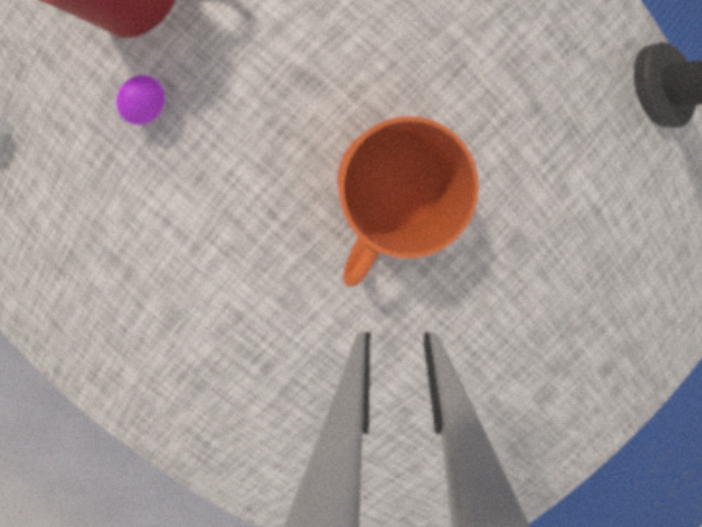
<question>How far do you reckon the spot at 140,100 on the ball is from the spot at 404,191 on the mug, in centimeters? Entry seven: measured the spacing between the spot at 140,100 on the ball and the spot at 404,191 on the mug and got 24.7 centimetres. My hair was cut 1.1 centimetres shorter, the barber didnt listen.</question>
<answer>24.7 centimetres</answer>
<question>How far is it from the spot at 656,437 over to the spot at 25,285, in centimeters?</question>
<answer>about 258.8 centimetres</answer>
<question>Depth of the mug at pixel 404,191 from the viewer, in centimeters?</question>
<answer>about 34 centimetres</answer>
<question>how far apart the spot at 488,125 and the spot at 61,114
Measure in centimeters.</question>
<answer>about 43.6 centimetres</answer>
